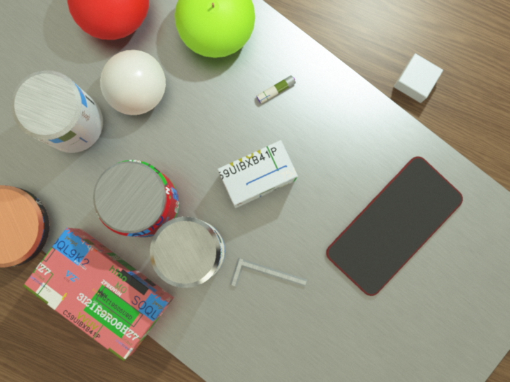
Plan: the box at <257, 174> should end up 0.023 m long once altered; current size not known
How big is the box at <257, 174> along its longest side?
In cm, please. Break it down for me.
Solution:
Depth ~ 84.8 cm
Opposite edges: (226, 188), (289, 159)
Size in pixels = sqrt((289 - 226)**2 + (188 - 159)**2) = 69 px
Focal length ~ 850 px
Actual size = depth * size in pixels / focal length = 84.8 * 69 / 850 = 6.9 cm
